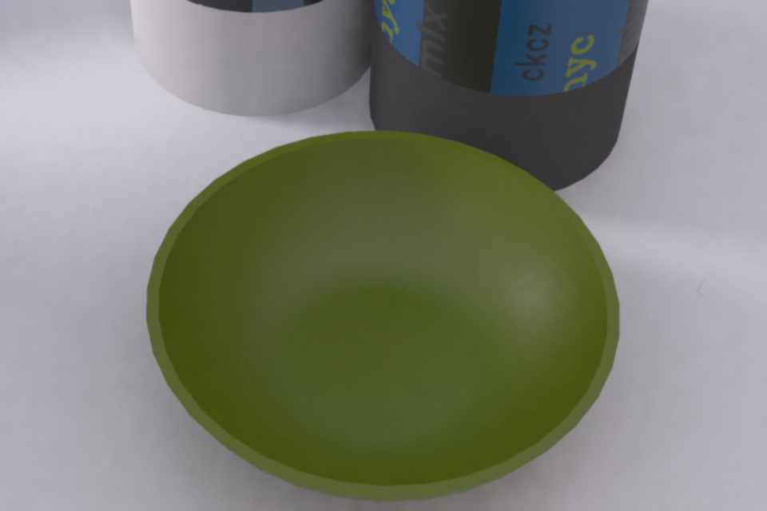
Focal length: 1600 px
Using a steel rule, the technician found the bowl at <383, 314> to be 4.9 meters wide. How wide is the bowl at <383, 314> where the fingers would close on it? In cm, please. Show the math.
4.9 meters can't be right, so I'll go by the picture.
Depth ≈ 38.7 cm
Endpoints: (146, 316), (619, 316)
Span in pixels = 619 - 146 = 473 px
Physical span = depth * span in pixels / focal length = 38.7 * 473 / 1600 = 11.4 cm
